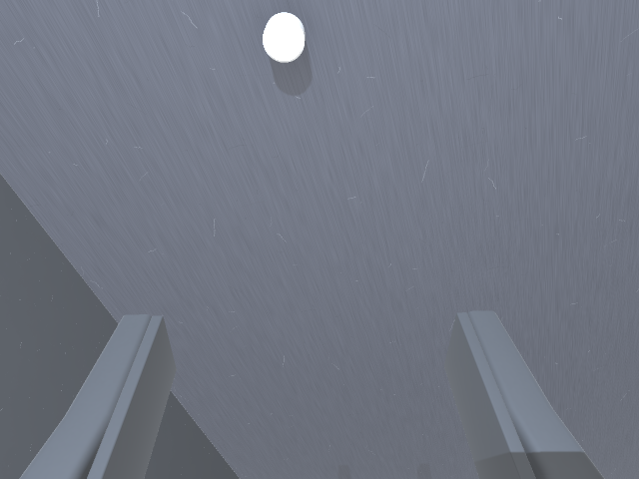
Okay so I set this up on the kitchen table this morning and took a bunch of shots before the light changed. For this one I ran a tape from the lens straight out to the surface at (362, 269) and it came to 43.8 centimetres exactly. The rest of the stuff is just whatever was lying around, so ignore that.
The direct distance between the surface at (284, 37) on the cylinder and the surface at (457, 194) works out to 19.3 centimetres.
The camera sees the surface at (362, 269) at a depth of 43.8 centimetres.
